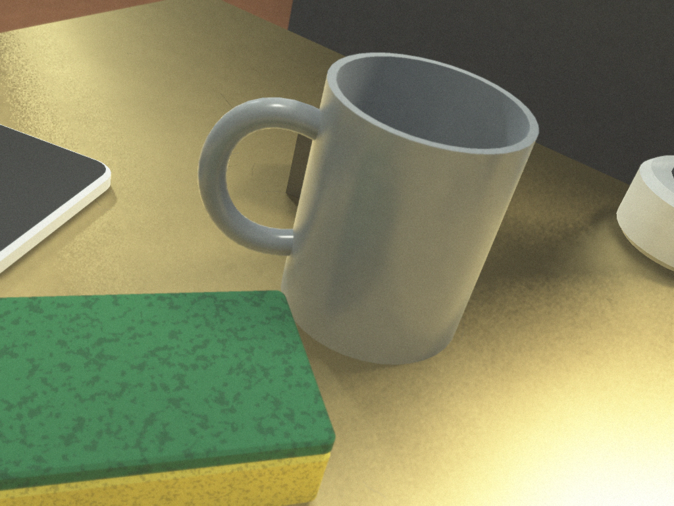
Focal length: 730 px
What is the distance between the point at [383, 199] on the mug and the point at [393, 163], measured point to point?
1.3 centimeters
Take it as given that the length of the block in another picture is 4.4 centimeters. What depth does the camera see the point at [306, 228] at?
25.1 centimeters
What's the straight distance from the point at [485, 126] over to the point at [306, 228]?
7.6 centimeters
